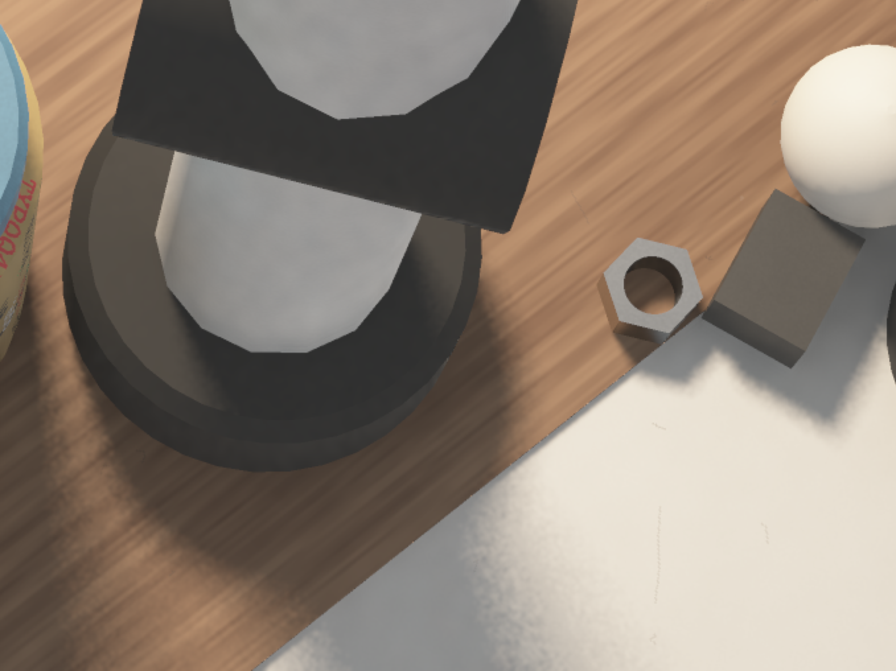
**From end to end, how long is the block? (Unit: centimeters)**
3.2 cm

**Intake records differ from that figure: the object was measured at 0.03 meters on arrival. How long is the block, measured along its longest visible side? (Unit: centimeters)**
3 cm

